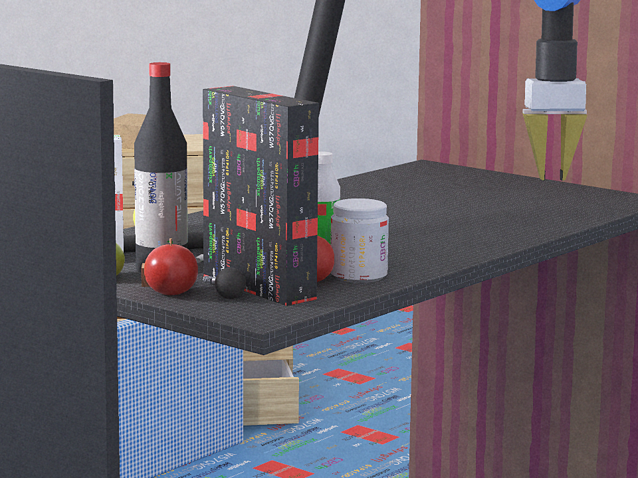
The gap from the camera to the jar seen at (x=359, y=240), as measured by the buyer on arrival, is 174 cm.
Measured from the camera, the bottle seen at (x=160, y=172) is 175 cm away.
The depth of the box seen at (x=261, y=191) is 167 cm.
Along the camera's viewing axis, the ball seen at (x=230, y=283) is 167 cm out.
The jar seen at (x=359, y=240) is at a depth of 174 cm.
